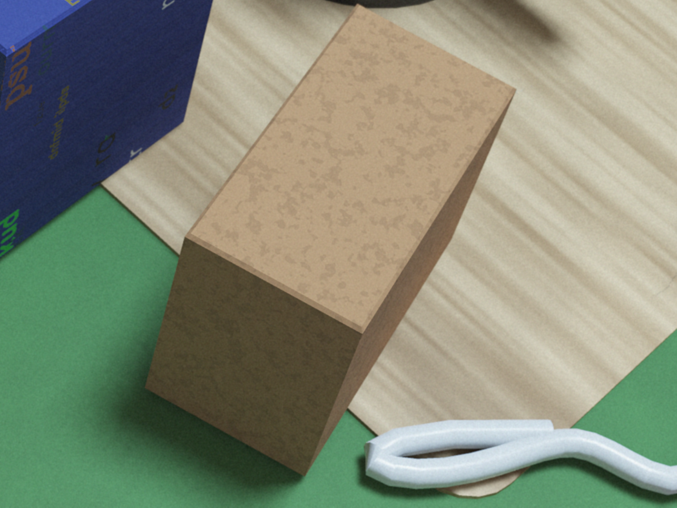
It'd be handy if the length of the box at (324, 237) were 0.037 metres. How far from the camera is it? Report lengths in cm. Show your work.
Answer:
Real size ≈ 9.4 cm
Edge pixels: (205, 421), (436, 46)
Apparent size = sqrt((436 - 205)^2 + (421 - 46)^2) = 440 px
Focal length ≈ 2050 px
Depth = focal length * real size / apparent size = 2050 * 9.4 / 440 = 43.8 cm
